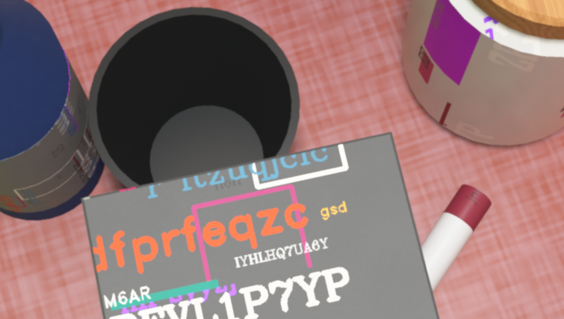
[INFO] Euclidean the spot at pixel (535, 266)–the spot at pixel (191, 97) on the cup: 0.156 metres
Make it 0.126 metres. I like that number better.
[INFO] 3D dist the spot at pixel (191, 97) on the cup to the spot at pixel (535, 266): 0.156 metres
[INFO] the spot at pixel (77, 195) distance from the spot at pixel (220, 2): 0.105 metres
